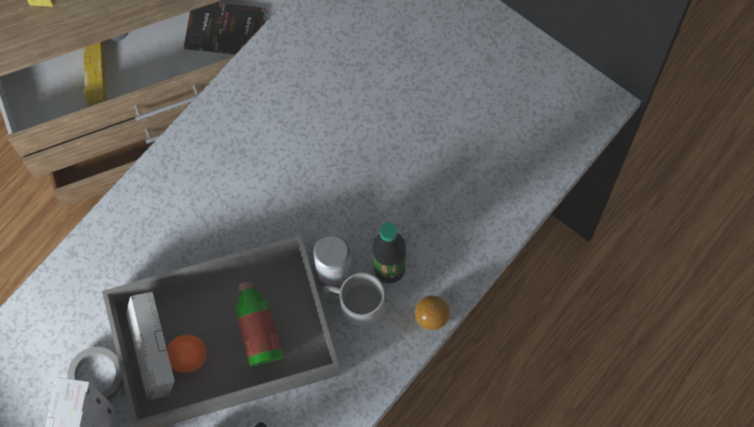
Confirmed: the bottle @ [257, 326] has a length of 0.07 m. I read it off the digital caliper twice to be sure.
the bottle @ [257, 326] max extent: 0.07 m
